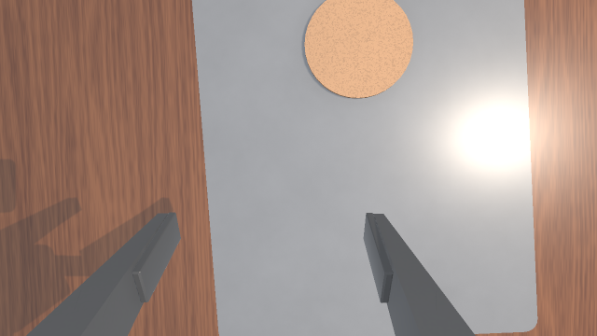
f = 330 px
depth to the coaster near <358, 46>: 29.1 cm.
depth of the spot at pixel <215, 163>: 30.6 cm.
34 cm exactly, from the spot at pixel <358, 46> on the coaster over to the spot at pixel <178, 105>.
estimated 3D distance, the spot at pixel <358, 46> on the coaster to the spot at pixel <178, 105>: 34 cm.
